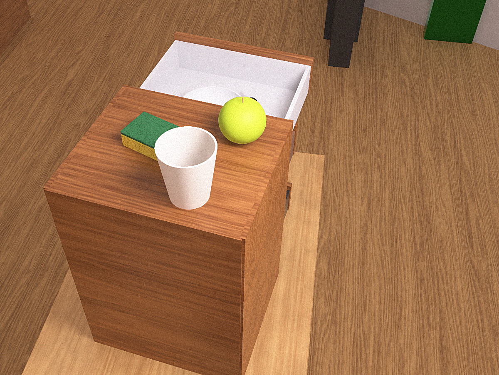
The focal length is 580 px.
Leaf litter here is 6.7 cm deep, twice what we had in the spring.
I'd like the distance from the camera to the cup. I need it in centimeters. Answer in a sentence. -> The depth is 87.7 cm.
